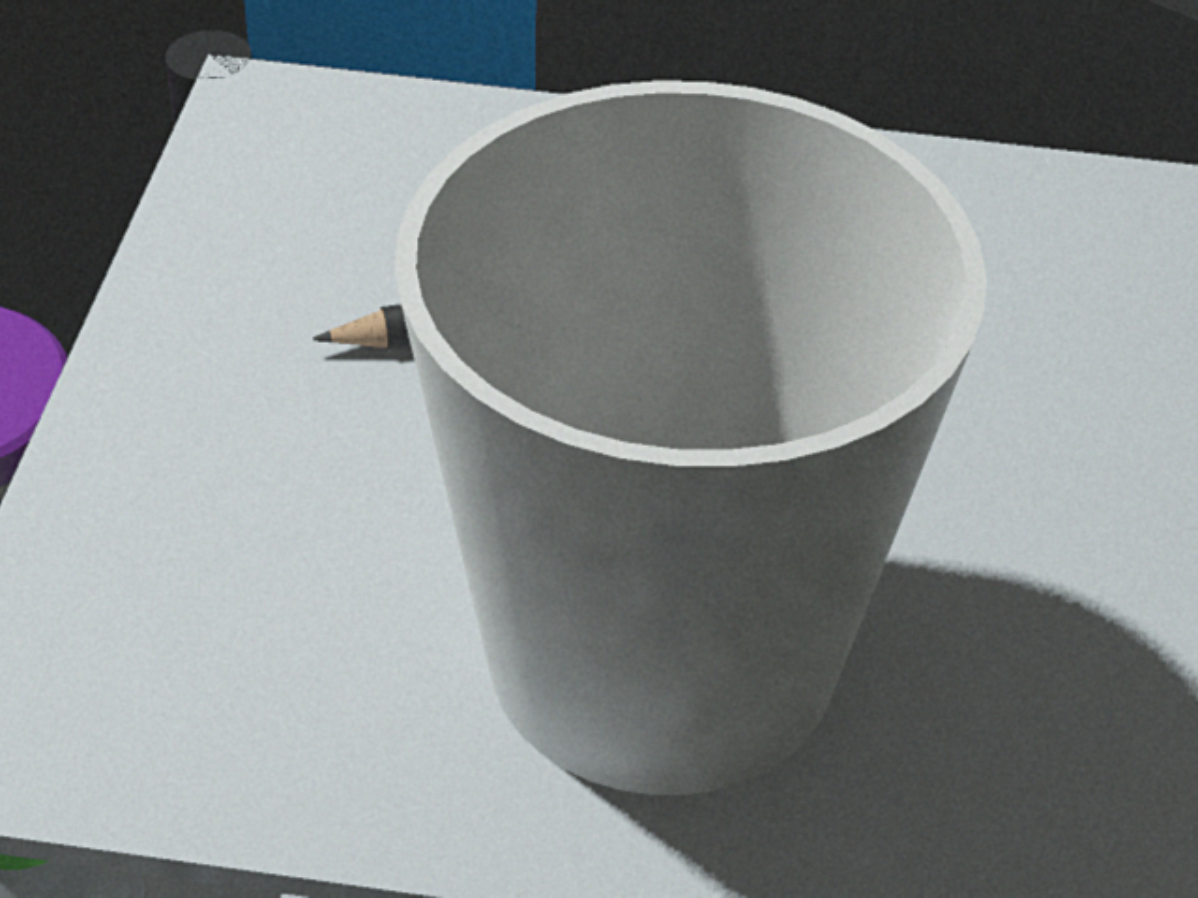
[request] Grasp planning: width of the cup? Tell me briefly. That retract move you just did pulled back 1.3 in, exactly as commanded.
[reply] The cup measures 3.1 in across.
